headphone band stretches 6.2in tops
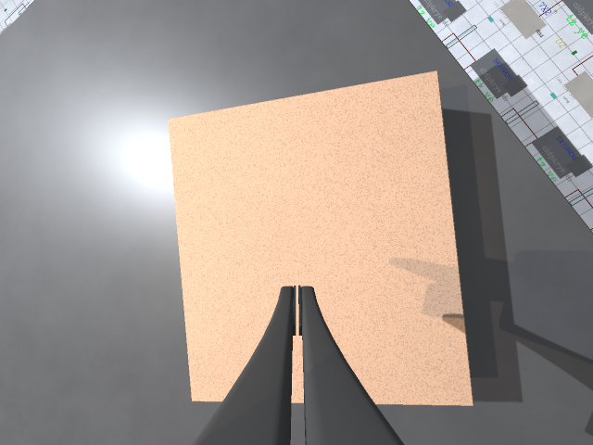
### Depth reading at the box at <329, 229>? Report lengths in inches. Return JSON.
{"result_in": 7.5}

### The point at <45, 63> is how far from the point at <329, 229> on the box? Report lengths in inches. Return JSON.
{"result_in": 14.1}

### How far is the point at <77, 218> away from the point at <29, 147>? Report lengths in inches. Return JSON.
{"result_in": 3.9}

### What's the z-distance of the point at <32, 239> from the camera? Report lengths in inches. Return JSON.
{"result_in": 11.9}

